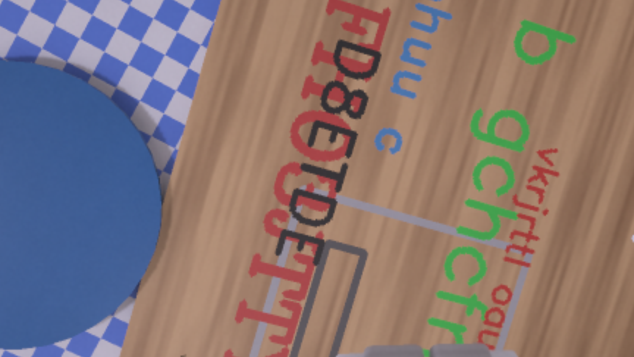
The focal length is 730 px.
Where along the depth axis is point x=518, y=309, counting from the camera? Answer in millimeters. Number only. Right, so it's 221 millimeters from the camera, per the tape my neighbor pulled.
221

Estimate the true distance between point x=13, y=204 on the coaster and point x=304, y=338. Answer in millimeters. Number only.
89

